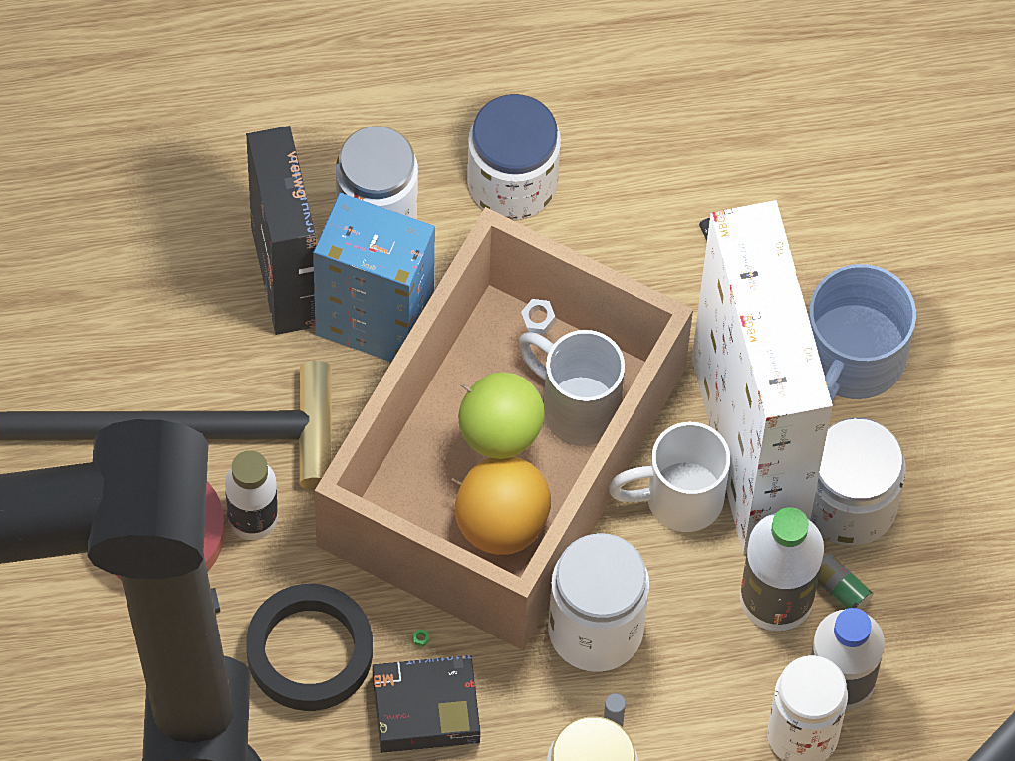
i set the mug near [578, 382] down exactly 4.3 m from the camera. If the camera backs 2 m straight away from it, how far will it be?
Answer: 6.3 m
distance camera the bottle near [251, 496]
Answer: 4.16 m
